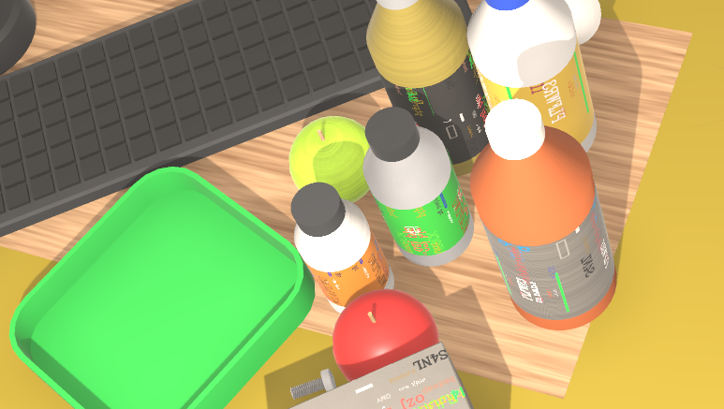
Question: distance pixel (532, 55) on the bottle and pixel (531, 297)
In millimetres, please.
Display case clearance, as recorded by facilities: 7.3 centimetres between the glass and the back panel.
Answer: 142

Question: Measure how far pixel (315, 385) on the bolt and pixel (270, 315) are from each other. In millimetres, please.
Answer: 65

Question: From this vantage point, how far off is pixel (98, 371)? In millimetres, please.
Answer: 1038

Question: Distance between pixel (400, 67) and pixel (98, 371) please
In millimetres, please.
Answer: 287

